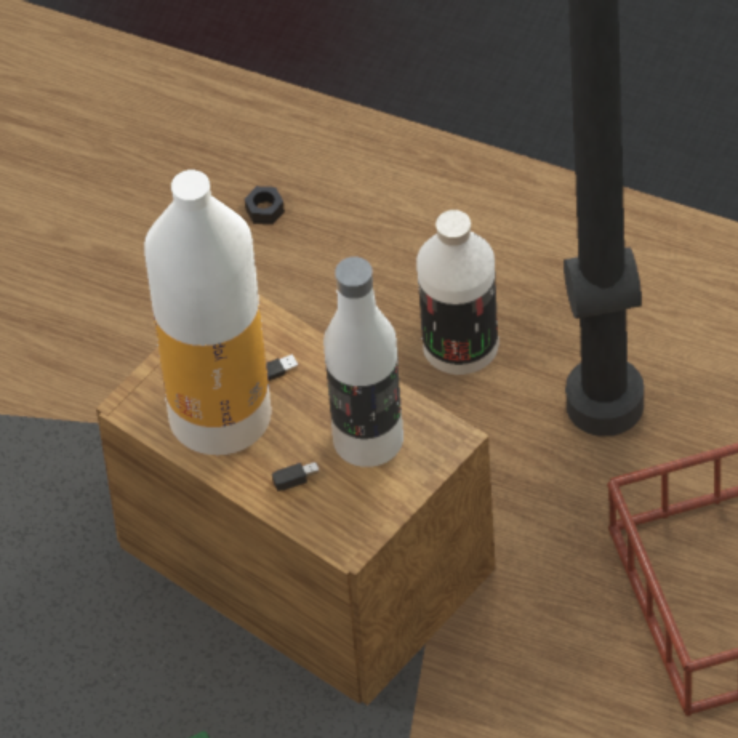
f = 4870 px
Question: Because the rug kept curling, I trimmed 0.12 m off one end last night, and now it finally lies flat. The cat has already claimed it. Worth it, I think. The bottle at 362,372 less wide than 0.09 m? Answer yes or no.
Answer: Yes.

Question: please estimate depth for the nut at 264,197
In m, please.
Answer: 4.54

